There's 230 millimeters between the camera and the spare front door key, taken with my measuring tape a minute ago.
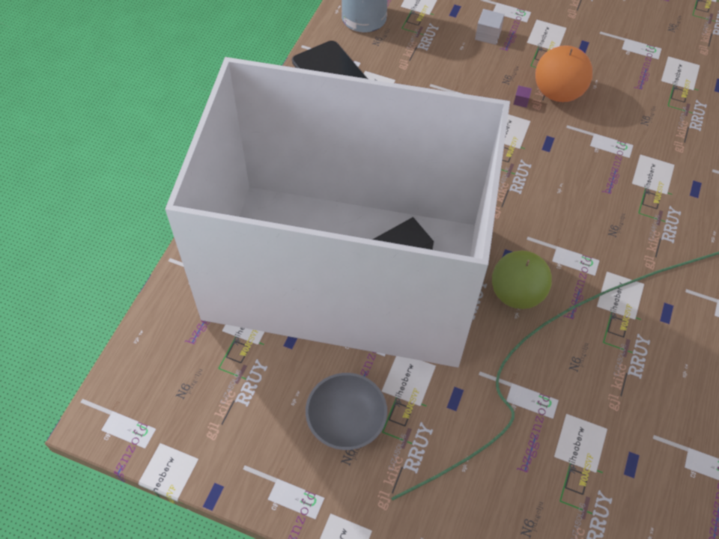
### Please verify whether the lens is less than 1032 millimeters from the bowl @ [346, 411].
Yes.

